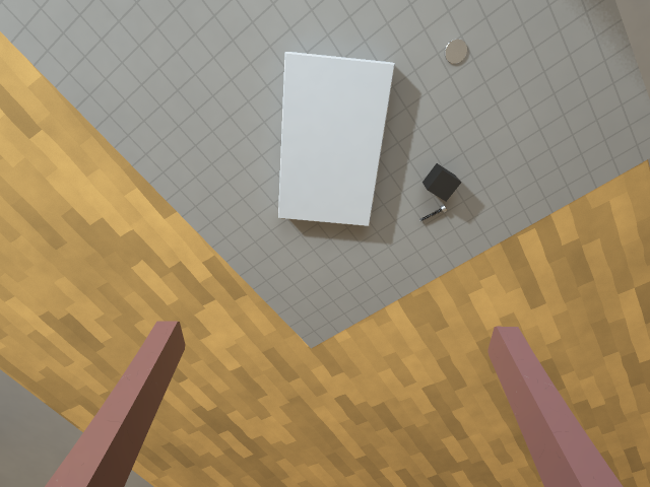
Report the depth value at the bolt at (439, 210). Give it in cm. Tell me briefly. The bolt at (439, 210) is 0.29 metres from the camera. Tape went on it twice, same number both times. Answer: In camera coordinates, the bolt at (439, 210) has a depth of 29 centimeters.
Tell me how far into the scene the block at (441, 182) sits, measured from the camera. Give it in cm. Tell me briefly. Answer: The depth of the block at (441, 182) is 26.6 centimeters.
